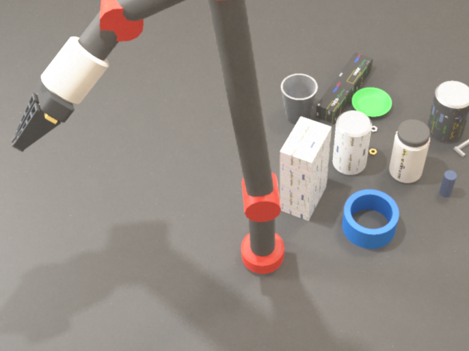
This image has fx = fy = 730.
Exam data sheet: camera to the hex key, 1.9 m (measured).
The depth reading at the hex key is 1.9 m.
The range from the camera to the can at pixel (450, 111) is 1.8 m.
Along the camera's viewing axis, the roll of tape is 1.8 m out.
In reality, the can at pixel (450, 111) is 0.1 m wide.
